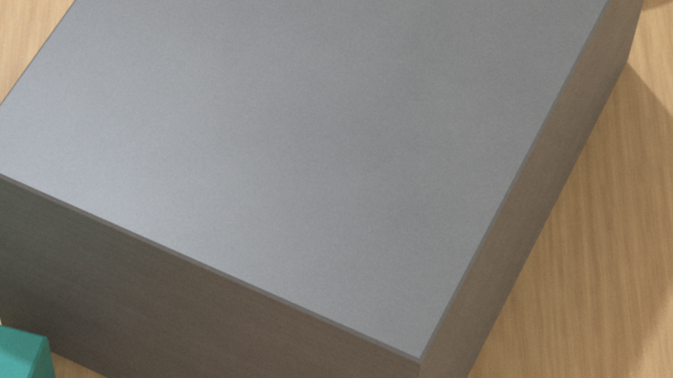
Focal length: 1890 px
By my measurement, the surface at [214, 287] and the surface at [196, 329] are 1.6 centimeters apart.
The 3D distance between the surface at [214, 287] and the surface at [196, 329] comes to 1.6 centimeters.
